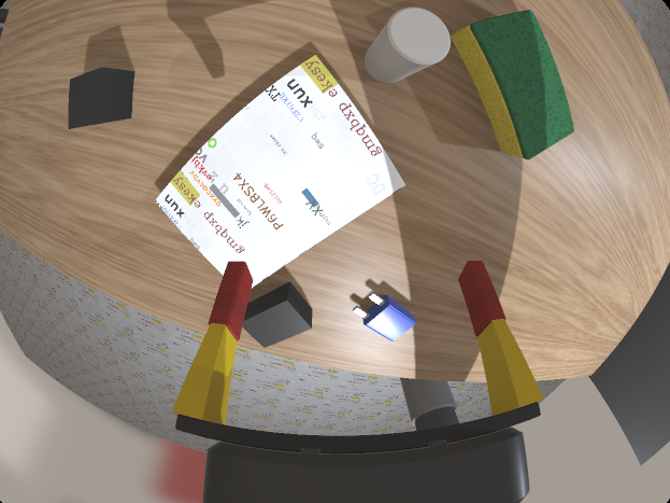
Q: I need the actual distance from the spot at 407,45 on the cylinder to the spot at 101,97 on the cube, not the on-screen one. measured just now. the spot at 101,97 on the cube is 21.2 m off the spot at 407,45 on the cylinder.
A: Roughly 21.2 centimeters. The 21.2 m figure must have the wrong number or unit.
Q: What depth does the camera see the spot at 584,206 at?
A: 21.9 centimeters
